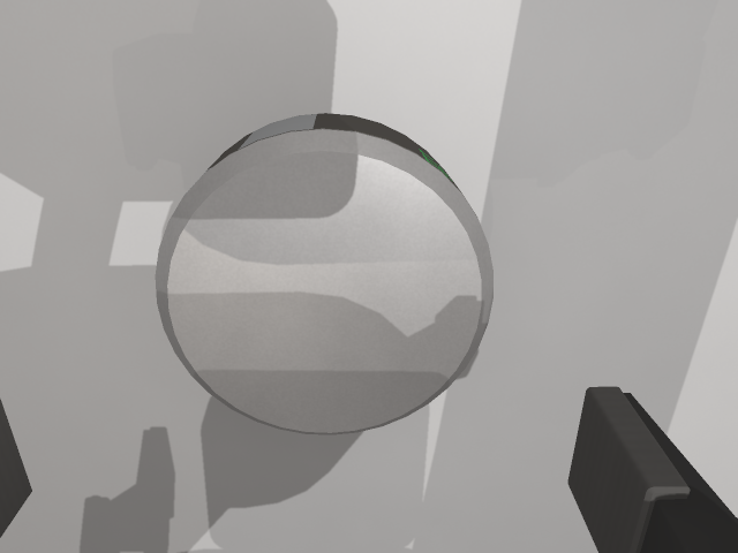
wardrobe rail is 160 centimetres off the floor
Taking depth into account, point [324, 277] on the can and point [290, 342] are 2 centimetres apart.
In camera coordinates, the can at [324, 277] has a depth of 13.5 centimetres.
